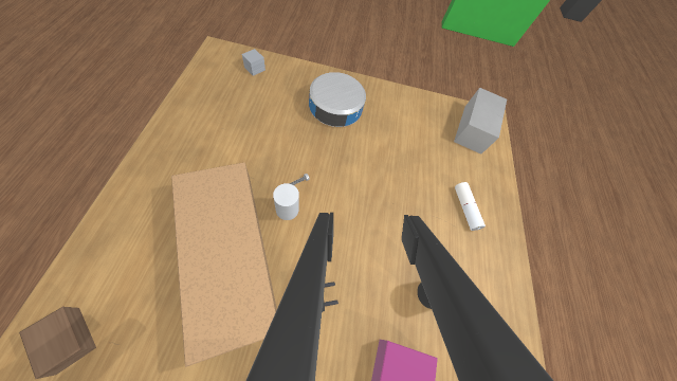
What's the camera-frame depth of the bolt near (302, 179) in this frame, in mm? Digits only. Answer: 352
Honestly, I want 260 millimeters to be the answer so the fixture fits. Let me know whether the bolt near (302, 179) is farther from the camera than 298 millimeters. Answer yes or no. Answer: yes
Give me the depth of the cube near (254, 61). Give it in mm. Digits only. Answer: 413
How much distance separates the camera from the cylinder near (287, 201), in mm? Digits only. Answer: 295
